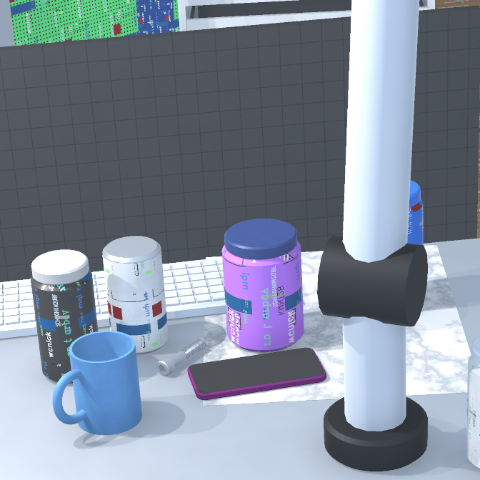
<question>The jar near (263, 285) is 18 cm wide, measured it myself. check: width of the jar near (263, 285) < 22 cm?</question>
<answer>yes</answer>
